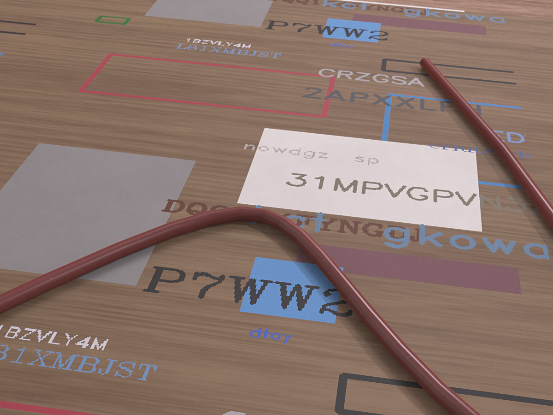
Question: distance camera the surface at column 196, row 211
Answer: Looks like 43 cm.

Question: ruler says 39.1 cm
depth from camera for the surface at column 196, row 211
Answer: 39.1 cm.

